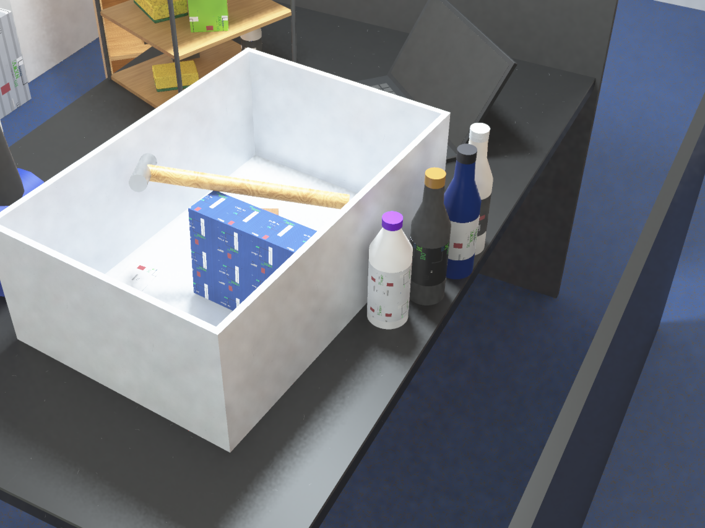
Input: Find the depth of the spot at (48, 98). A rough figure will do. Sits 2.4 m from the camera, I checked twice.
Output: 2.4 m
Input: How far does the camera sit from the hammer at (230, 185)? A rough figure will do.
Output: 1.1 m
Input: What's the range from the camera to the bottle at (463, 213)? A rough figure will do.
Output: 1.1 m
